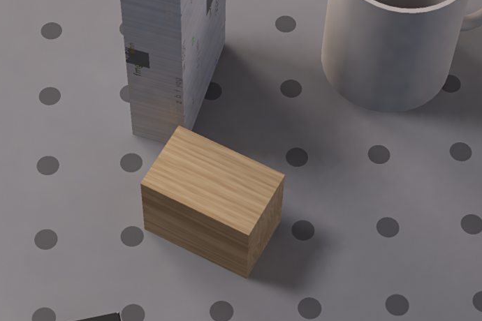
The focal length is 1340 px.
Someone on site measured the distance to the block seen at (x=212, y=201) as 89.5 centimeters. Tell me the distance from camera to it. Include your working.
Distance from the camera ≈ 89.5 cm, as given
No estimate is needed, so the answer is 89.5 cm.
